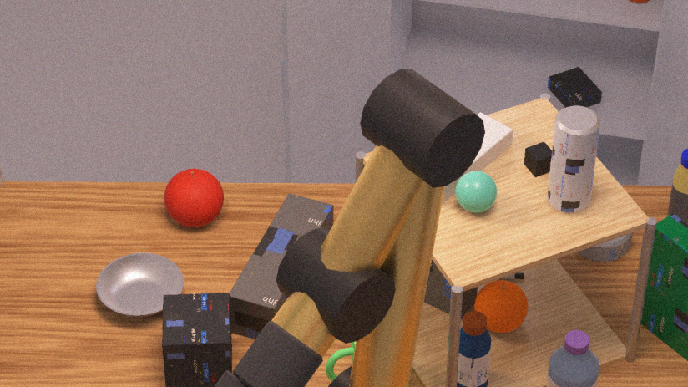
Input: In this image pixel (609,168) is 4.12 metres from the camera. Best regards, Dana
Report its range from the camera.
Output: 4.12 metres
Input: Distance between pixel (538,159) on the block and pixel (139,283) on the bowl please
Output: about 0.59 metres
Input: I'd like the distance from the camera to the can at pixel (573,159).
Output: about 2.29 metres
